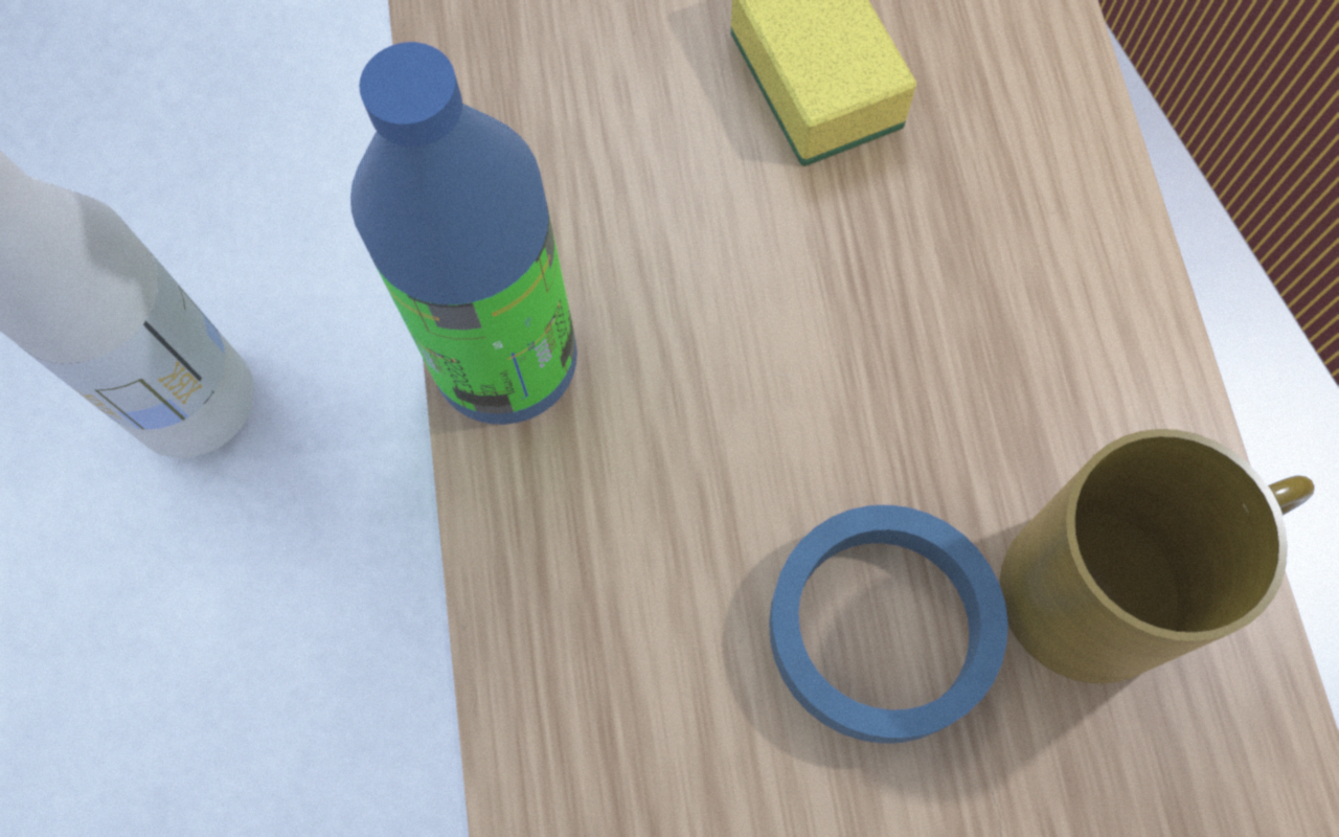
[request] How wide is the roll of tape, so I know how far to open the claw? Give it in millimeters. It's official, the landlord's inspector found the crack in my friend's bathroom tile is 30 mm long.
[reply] 100 mm
